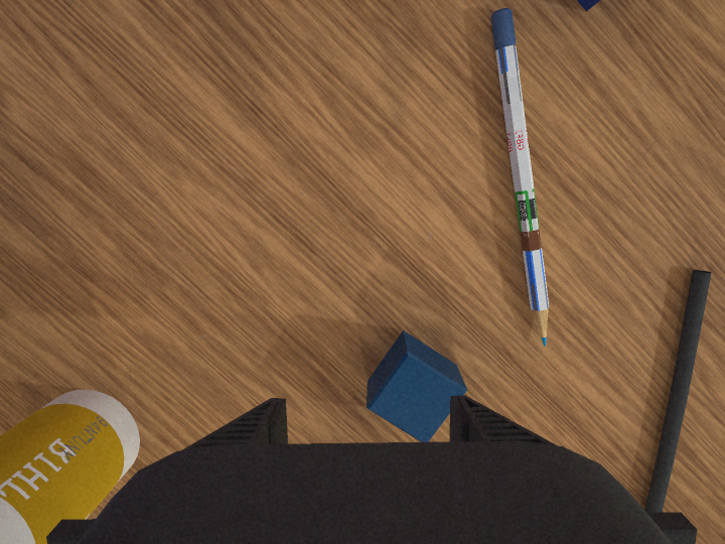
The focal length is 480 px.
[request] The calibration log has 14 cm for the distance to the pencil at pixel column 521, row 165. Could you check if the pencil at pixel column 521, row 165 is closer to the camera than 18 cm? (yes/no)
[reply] yes
